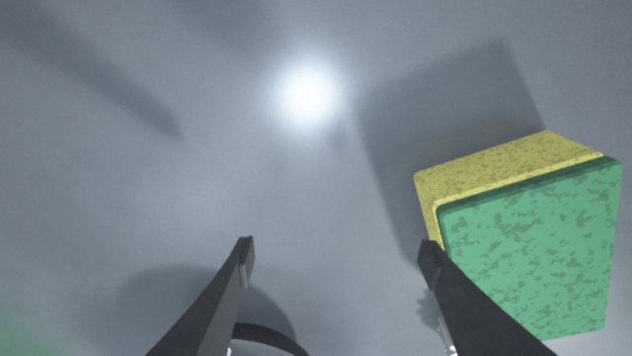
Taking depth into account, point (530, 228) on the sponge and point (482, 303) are 4.4 centimetres apart.
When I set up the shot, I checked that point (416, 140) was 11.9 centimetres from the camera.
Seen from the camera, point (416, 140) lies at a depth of 11.9 centimetres.
